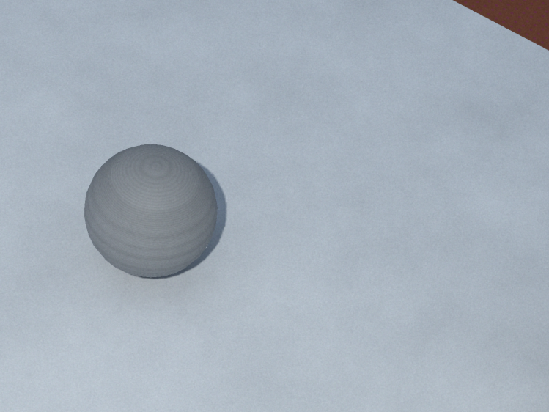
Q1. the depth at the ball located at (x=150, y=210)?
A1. ~0.643 m.

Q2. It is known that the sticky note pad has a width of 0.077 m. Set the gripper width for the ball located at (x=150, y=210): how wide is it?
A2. ~0.051 m.

